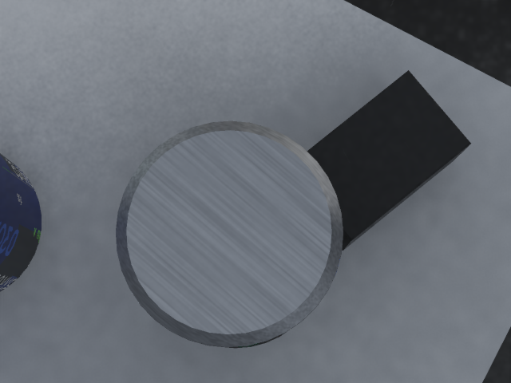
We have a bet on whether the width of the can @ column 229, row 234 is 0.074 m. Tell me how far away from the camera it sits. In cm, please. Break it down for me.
Physical size ≈ 7.3 cm
Edge pixels: (149, 314), (309, 154)
Size in pixels = √((309 − 149)² + (314 − 154)²) = 226 px
Focal length ≈ 1040 px
Distance = focal length × physical size / size in pixels = 1040 × 7.3 / 226 = 33.6 cm
